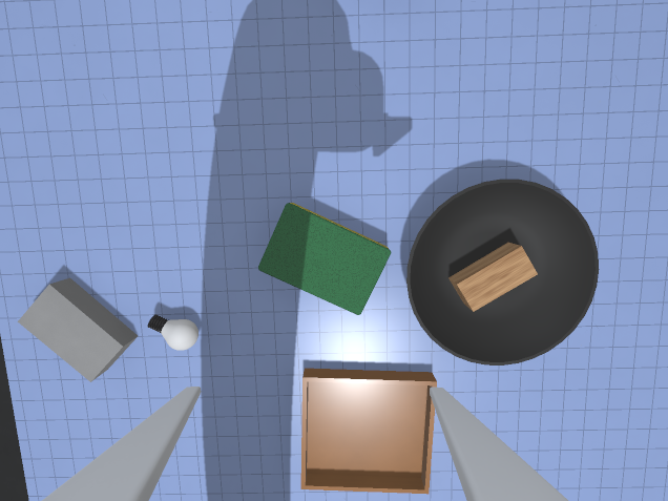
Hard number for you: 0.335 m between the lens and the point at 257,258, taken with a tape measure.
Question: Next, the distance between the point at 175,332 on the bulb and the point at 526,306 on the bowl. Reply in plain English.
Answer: Straight line: 0.315 m.

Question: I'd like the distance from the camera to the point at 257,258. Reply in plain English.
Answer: Using the given value, 0.335 m.

